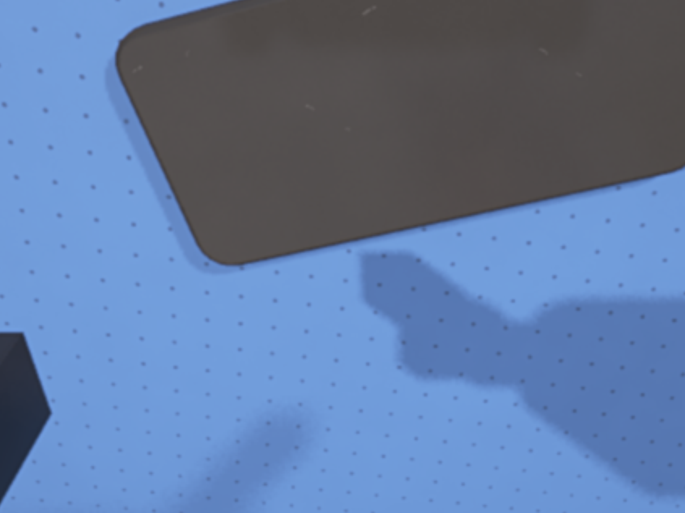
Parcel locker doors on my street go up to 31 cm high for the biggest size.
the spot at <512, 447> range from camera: 25.7 cm
